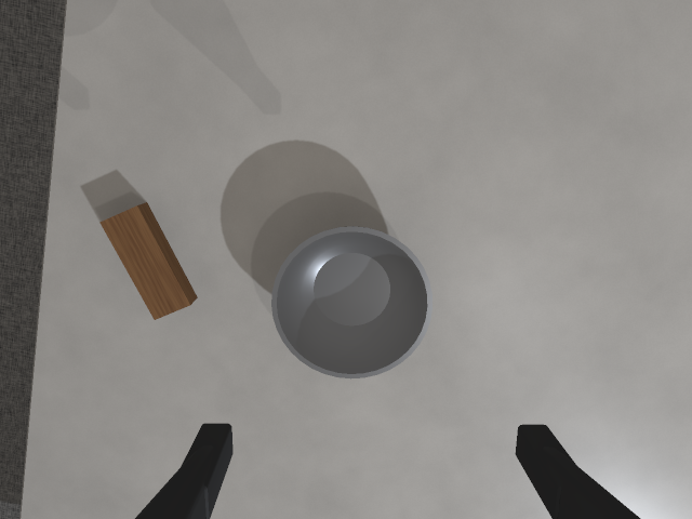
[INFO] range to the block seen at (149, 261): 0.294 metres.
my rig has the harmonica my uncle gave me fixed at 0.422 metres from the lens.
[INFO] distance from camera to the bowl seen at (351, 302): 0.31 metres.
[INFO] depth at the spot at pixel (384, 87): 0.281 metres.
